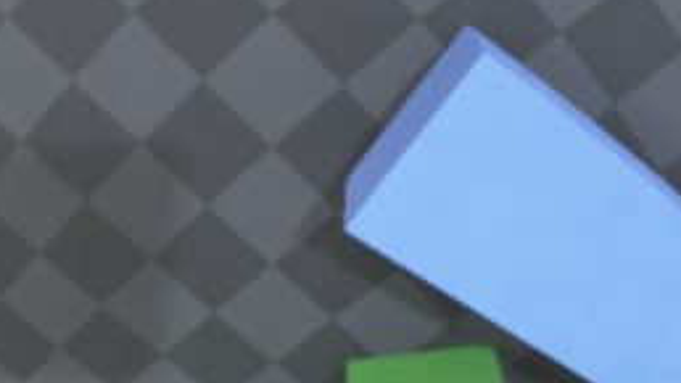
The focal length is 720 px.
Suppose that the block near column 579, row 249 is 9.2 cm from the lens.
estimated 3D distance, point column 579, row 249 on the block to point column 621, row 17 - 3.3 cm.
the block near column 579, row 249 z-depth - 9.2 cm.
